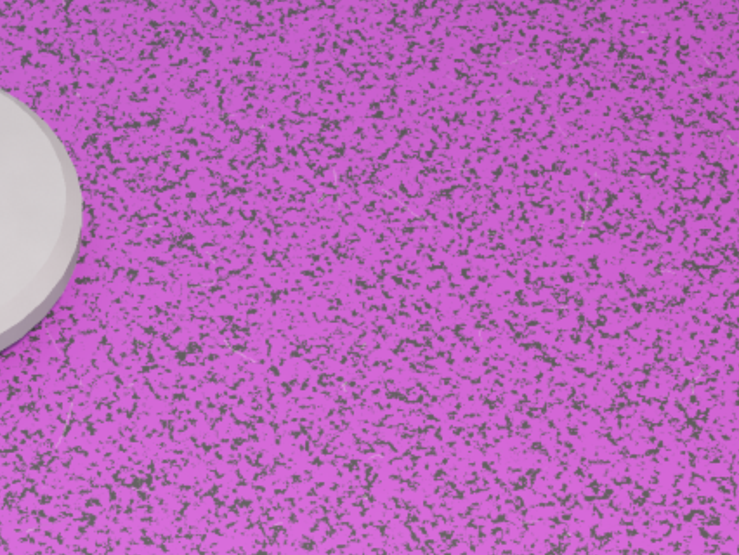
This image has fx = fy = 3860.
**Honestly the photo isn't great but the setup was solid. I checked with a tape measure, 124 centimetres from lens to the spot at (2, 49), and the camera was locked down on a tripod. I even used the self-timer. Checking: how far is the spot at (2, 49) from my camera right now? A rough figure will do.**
124 centimetres.

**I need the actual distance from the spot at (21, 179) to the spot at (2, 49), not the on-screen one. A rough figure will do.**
About 8 centimetres.

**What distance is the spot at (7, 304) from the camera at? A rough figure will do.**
About 115 centimetres.

